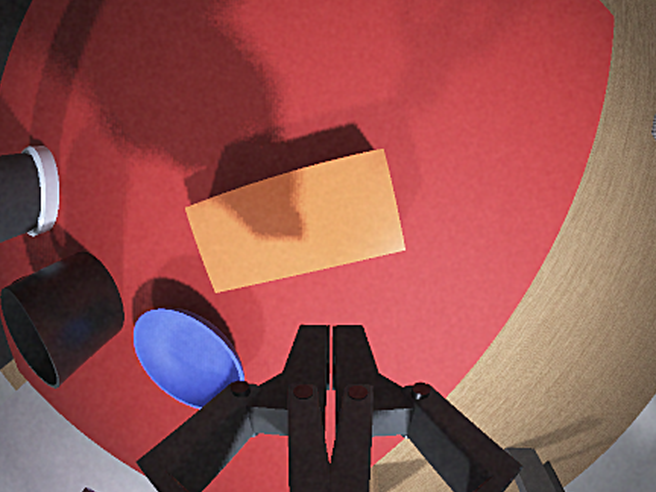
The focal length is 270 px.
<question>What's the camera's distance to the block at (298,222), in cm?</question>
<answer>around 14 cm</answer>
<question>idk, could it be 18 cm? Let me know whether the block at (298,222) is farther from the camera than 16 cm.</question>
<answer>no</answer>
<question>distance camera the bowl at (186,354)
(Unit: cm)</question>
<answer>around 19 cm</answer>
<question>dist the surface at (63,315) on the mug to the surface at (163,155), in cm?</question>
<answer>around 14 cm</answer>
